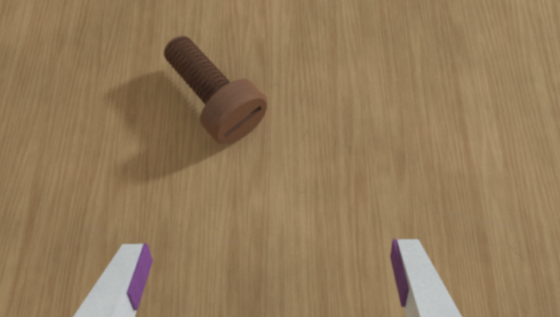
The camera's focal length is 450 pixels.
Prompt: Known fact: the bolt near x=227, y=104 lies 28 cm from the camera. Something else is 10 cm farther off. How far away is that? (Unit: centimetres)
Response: 38

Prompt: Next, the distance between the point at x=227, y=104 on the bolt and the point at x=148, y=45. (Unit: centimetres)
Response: 12.3

